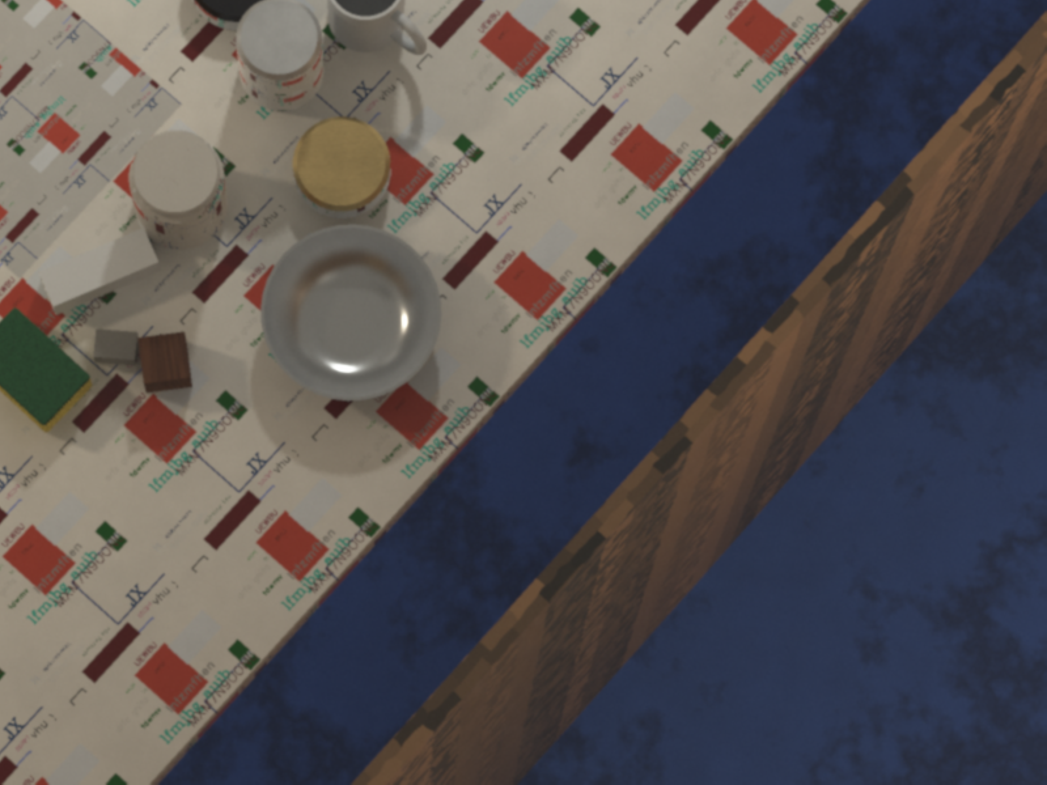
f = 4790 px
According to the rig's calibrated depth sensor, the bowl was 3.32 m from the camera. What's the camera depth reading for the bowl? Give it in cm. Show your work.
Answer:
Distance from the camera ≈ 332.0 cm (from the question)
So the depth is 332.0 cm.
